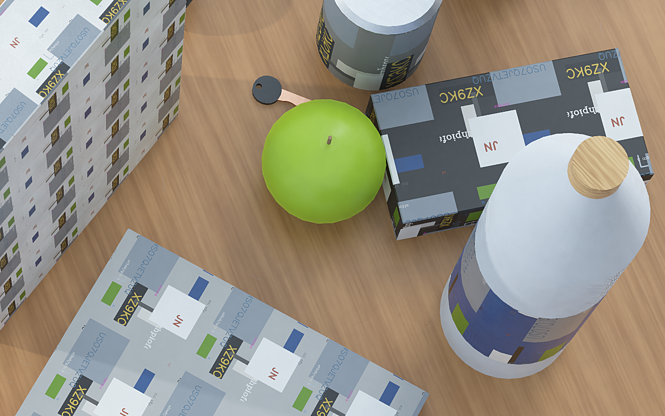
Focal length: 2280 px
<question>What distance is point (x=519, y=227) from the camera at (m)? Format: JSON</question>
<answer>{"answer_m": 1.26}</answer>
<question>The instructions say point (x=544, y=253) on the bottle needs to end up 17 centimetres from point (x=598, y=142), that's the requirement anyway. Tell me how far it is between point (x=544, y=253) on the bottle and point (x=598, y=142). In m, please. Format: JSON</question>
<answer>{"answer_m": 0.08}</answer>
